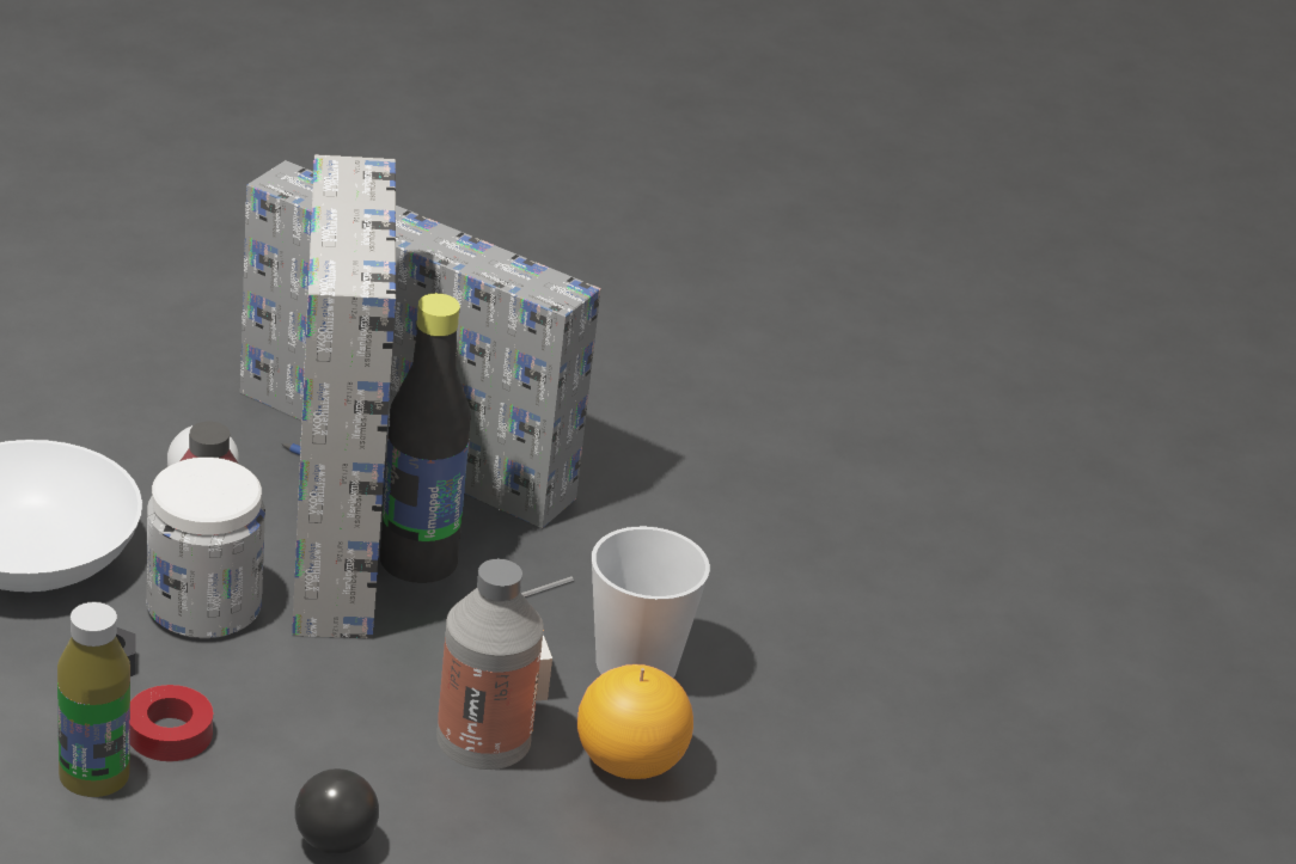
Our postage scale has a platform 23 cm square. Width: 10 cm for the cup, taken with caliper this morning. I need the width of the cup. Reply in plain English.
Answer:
It's 10 cm, as stated.
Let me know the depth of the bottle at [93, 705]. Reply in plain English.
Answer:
The camera is 255 cm from the bottle at [93, 705].
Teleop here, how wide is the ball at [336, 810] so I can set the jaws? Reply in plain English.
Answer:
7 cm wide.
